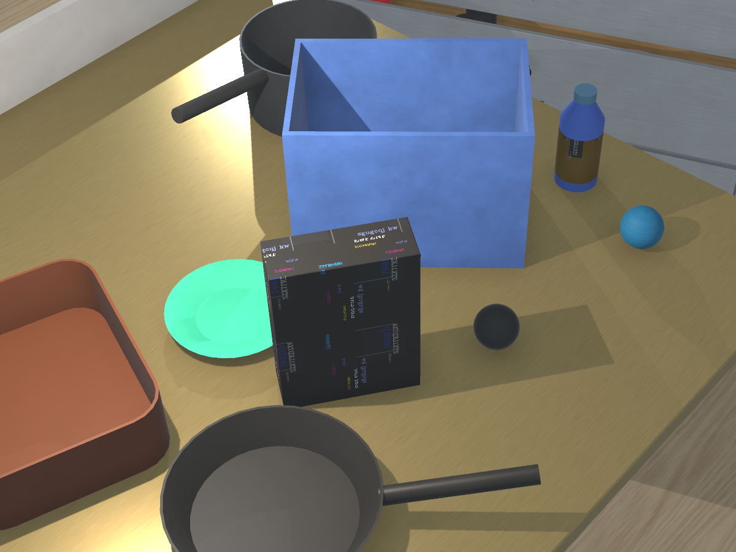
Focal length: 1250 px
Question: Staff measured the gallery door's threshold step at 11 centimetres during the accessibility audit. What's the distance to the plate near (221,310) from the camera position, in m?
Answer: Around 1.59 metres.

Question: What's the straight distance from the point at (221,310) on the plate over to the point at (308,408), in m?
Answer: Close to 0.23 metres.

